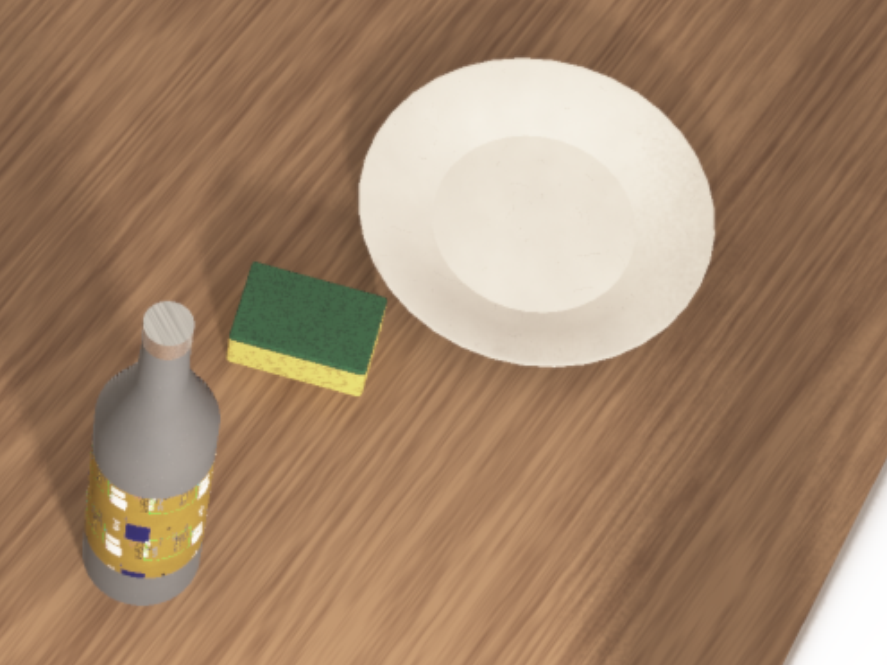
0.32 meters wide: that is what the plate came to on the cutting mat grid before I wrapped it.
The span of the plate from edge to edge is 0.32 meters.
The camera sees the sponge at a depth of 3.69 meters.
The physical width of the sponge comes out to 0.12 meters.
